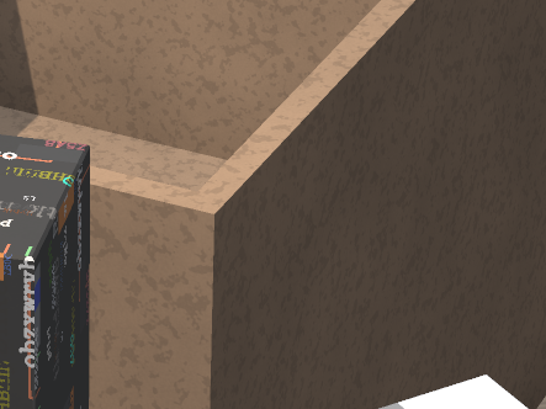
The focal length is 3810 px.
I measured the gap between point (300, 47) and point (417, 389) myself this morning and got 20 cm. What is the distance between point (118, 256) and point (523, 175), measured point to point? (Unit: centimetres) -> 20
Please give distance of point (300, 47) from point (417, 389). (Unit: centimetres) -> 20
